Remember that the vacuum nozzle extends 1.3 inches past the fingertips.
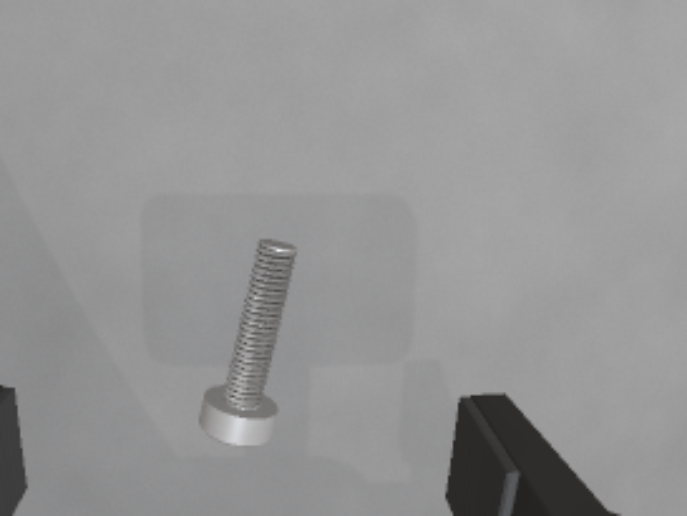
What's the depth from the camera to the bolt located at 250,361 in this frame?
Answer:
About 6.5 inches.
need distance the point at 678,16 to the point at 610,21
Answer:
Roughly 1 inch.
